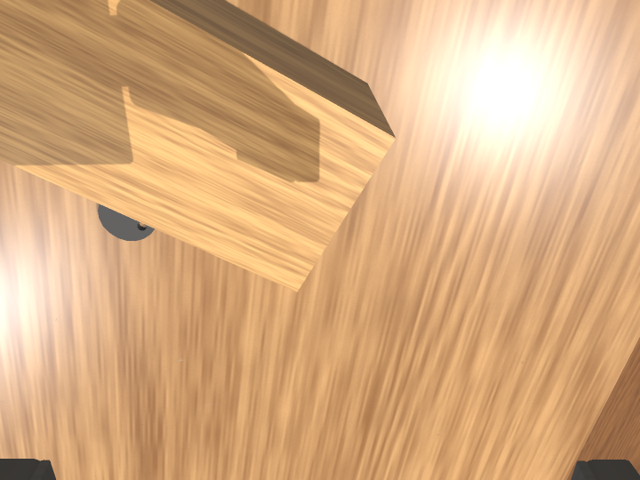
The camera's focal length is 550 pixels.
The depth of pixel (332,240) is 25 centimetres.
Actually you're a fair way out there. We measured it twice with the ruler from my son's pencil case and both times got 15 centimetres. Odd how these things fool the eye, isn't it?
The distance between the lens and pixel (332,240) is 15 centimetres.
